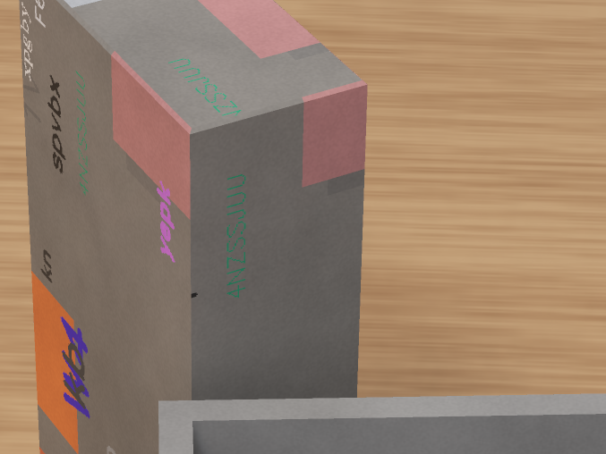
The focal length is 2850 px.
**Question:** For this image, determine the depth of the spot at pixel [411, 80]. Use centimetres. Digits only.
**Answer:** 92.7

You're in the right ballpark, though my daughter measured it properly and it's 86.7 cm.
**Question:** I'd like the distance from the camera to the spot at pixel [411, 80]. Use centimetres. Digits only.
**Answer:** 86.7

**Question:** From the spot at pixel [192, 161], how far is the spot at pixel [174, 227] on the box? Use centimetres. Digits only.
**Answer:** 2

